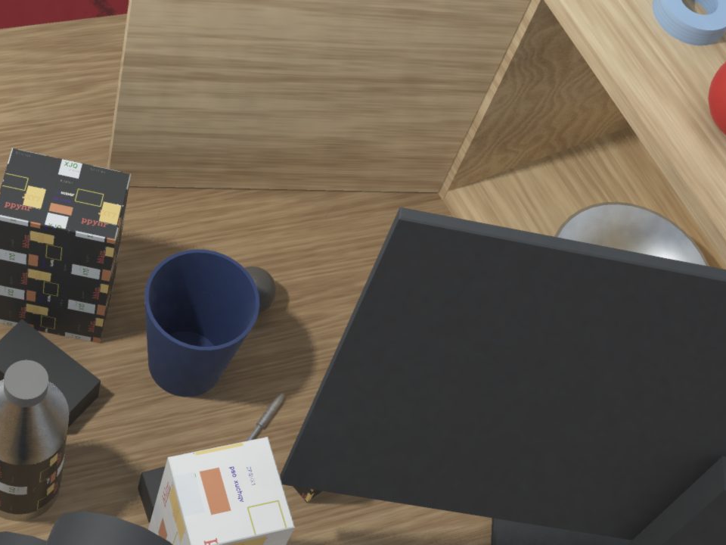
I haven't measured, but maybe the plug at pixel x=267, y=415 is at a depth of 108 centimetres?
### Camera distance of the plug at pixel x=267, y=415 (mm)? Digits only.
1256

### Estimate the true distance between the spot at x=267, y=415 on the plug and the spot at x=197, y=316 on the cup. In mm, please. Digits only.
103

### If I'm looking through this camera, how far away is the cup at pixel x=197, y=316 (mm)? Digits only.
1265

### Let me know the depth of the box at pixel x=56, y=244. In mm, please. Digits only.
1133

